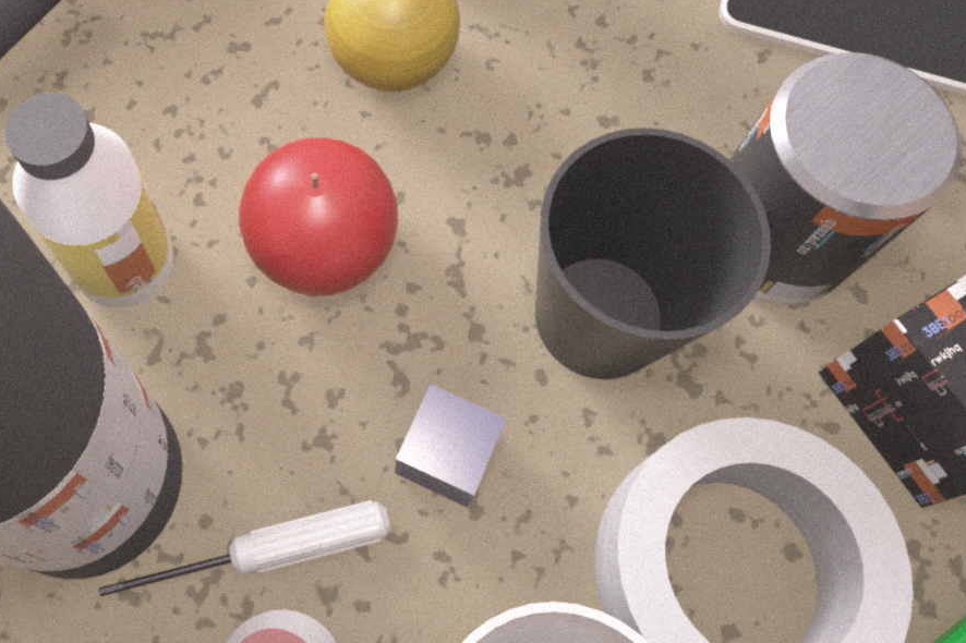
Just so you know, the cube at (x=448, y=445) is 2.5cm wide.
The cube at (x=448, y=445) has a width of 2.5cm.
